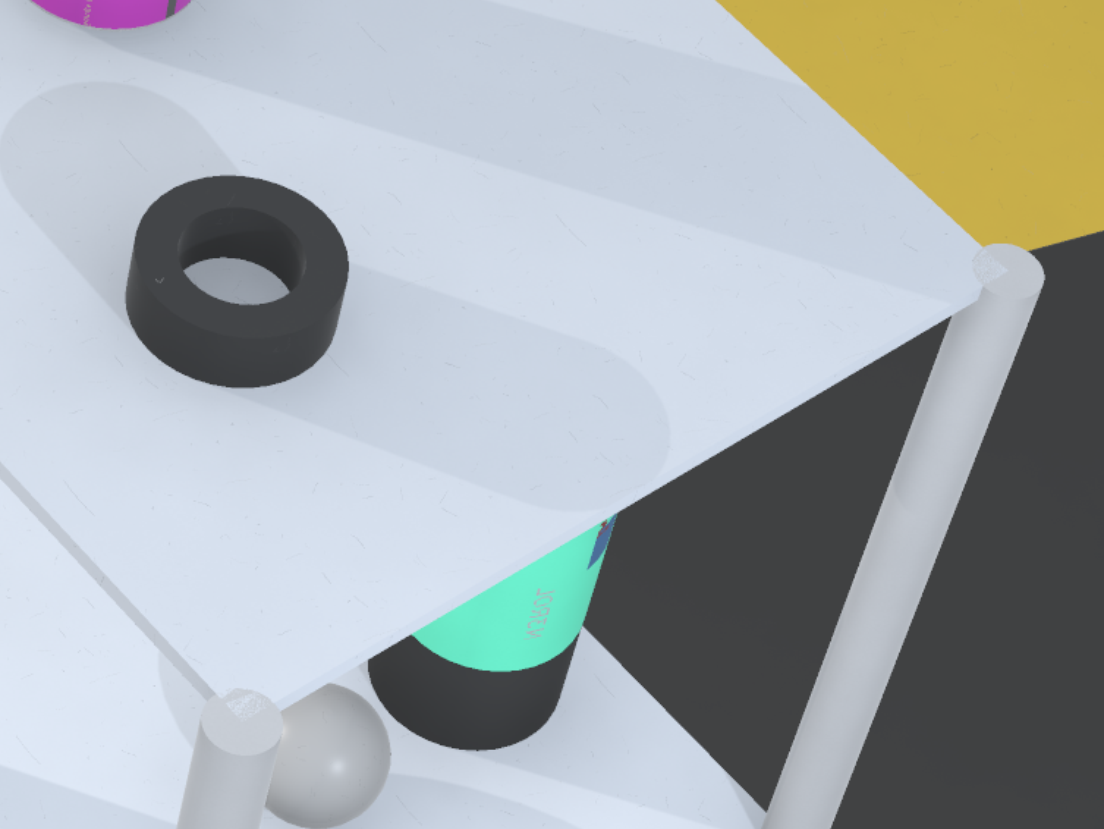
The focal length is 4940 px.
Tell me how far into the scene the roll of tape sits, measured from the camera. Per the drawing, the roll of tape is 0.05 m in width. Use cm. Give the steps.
True size ~ 5.0 cm (given)
Endpoints: (130, 262), (342, 301)
Apparent size = sqrt((342 - 130)**2 + (301 - 262)**2) = 216 px
Distance from the camera = focal length * true size / apparent size = 4940 * 5.0 / 216 = 114.4 cm
